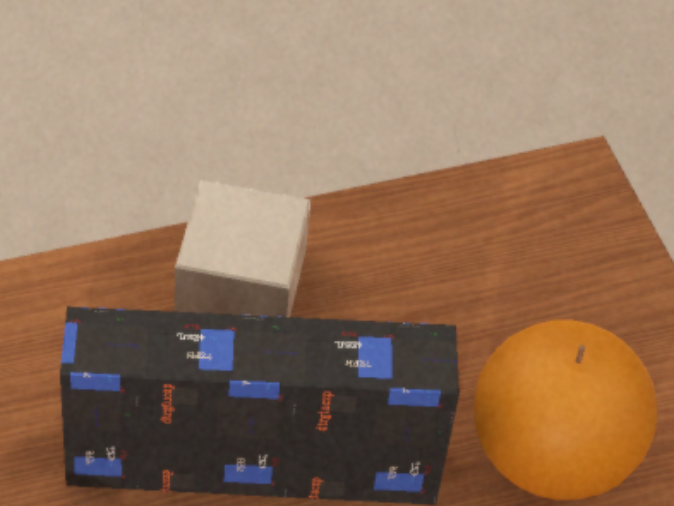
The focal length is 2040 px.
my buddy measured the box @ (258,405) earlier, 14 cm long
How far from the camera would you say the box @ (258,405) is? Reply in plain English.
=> The depth at the box @ (258,405) is 73 cm.
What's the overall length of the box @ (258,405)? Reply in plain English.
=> Along its longest axis, the box @ (258,405) measures 14 cm.
